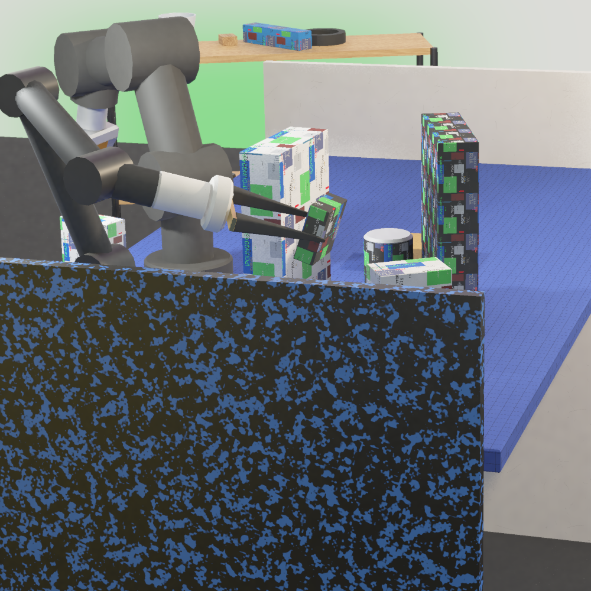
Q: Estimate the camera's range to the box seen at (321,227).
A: That's 7.6 feet.
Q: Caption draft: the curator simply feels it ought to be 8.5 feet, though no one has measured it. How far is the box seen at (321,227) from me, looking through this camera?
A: The box seen at (321,227) sits about 7.6 feet away.
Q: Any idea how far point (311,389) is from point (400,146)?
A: I get 5.5 feet.
